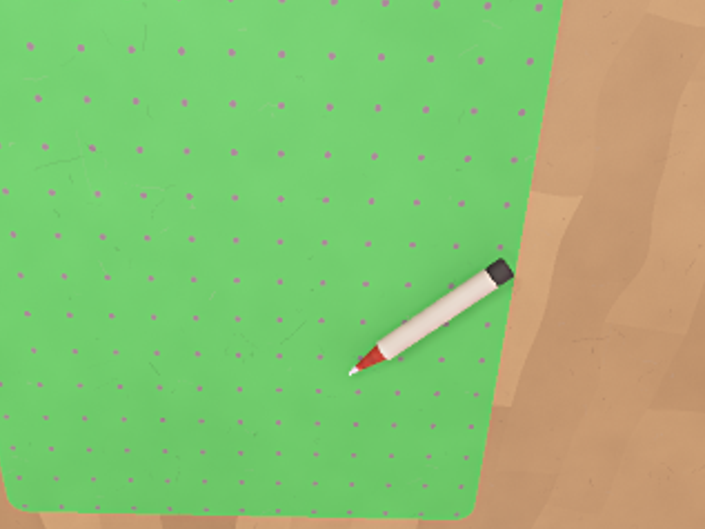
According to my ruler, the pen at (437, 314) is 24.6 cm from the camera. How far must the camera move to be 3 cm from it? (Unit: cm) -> 21.6
